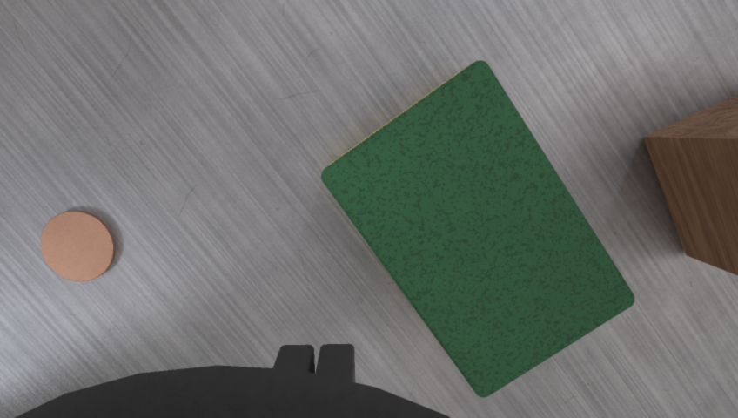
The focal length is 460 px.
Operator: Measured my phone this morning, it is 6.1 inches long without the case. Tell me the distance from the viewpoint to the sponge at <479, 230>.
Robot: 5.4 inches
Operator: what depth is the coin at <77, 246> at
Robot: 6.3 inches
